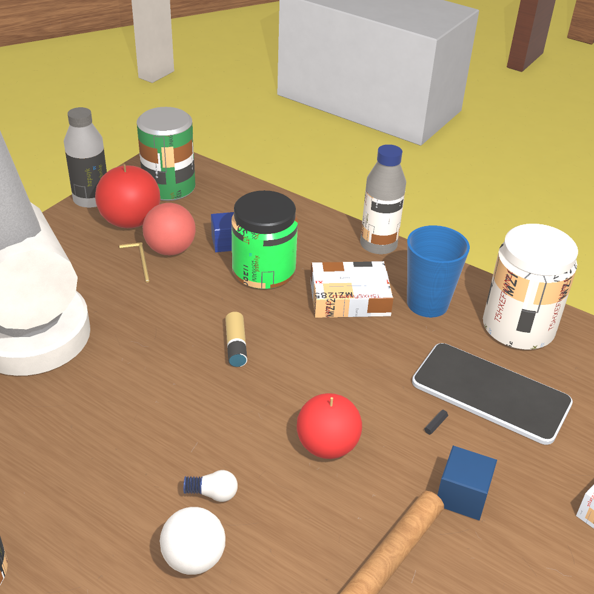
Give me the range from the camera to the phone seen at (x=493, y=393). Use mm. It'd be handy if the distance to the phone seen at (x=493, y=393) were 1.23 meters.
922
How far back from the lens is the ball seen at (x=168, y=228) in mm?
1052
